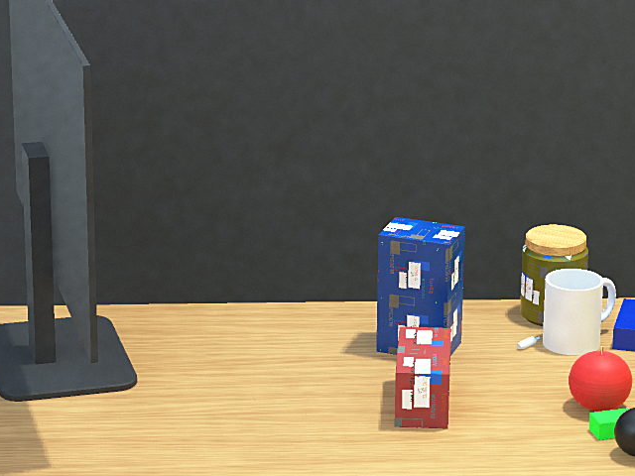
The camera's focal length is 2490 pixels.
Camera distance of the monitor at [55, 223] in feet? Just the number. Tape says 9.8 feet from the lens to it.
9.8

